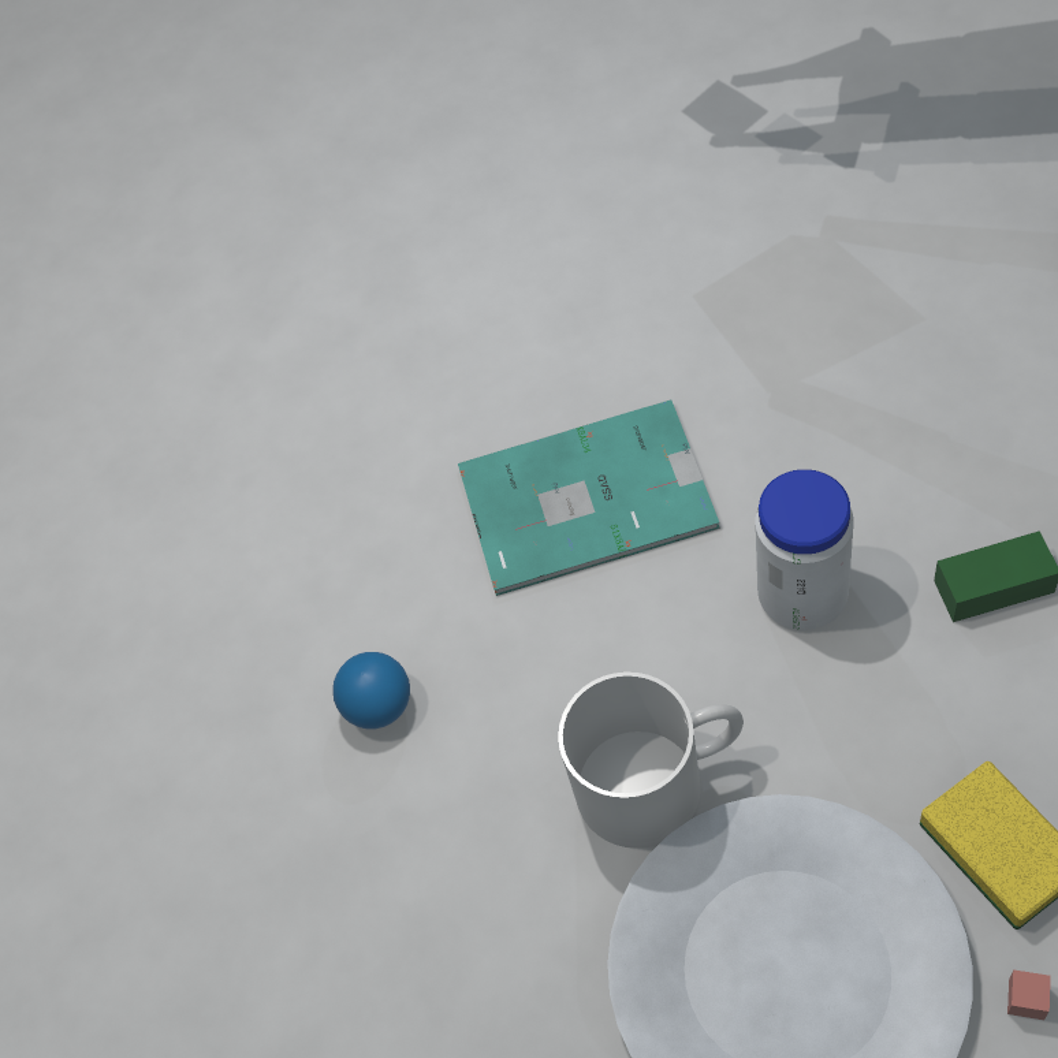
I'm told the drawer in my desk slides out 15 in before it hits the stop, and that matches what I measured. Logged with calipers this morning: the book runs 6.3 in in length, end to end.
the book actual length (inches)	6.3
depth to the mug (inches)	39.1
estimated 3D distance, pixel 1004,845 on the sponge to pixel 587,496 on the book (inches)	14.3
